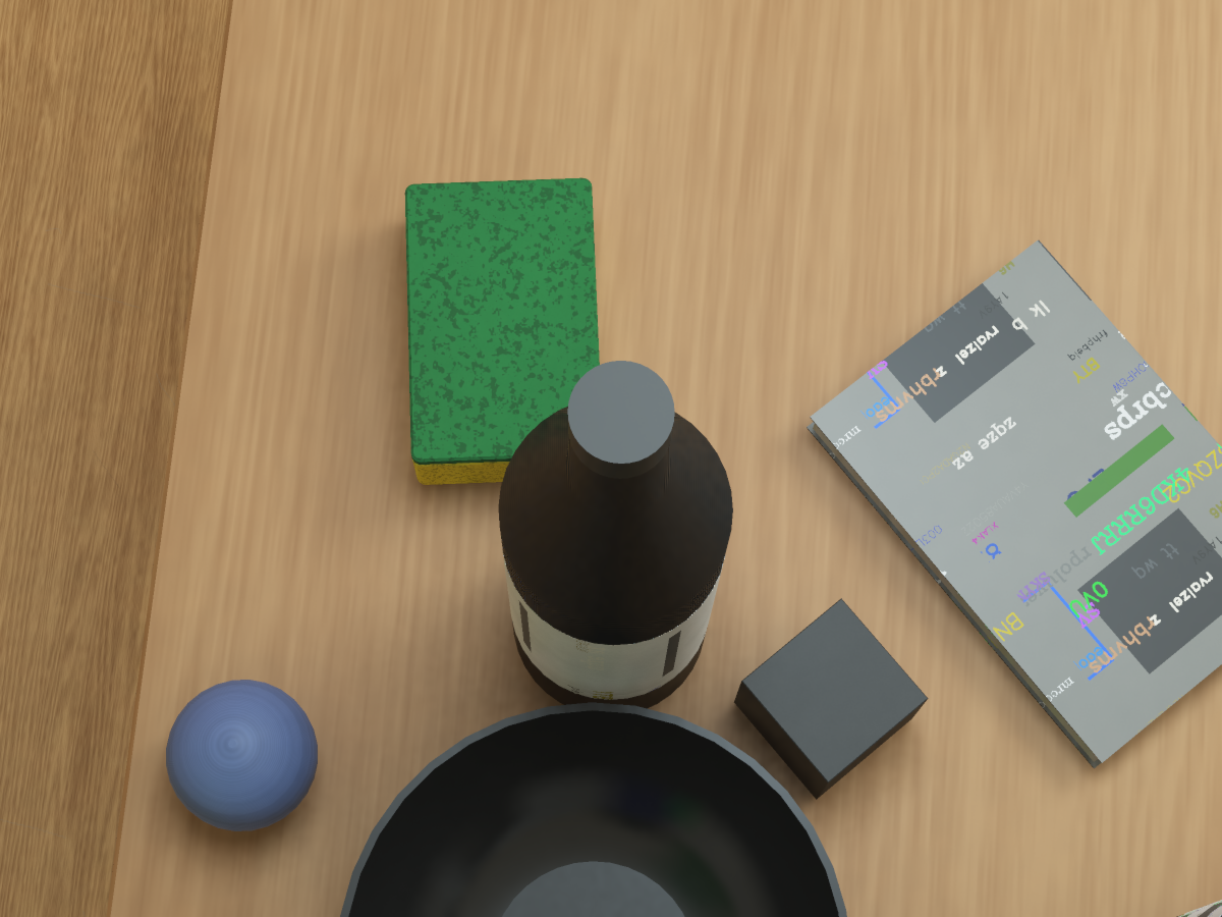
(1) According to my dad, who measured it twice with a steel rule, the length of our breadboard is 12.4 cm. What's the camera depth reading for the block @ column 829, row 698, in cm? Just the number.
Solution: 95
